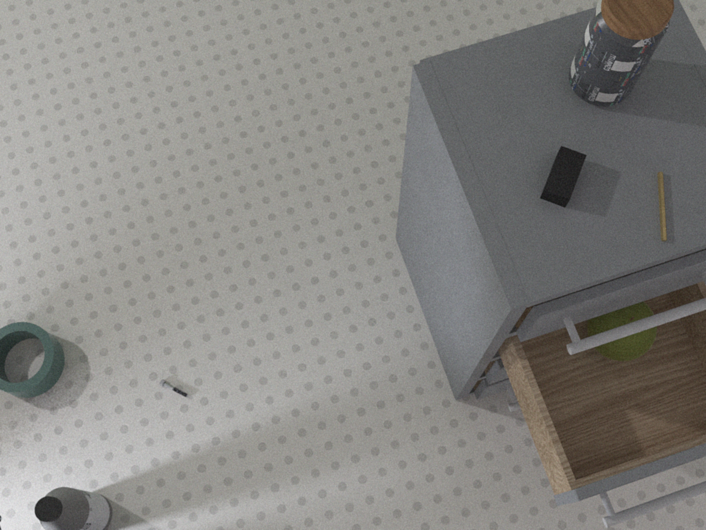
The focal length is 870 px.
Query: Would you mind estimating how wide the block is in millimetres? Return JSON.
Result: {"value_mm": 26}
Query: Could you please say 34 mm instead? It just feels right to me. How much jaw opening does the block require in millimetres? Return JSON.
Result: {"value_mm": 26}
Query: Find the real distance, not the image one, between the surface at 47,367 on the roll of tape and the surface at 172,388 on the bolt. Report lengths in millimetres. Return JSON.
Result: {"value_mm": 178}
